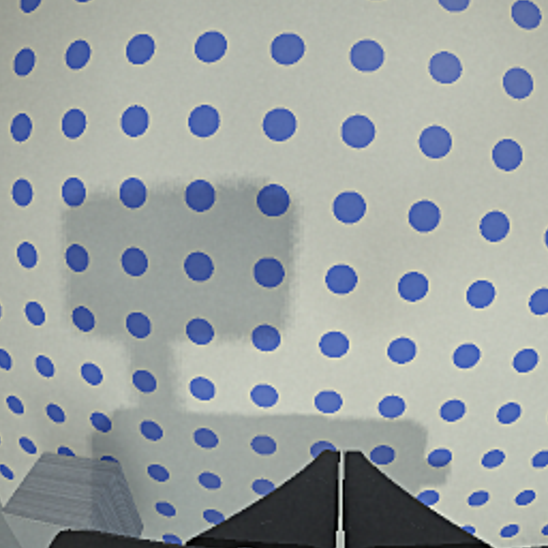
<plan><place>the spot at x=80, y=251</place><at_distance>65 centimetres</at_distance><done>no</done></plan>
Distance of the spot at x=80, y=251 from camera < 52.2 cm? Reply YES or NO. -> YES.
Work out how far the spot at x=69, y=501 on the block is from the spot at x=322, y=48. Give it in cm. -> 19.2 cm.
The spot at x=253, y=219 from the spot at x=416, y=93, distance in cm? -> 6.5 cm.
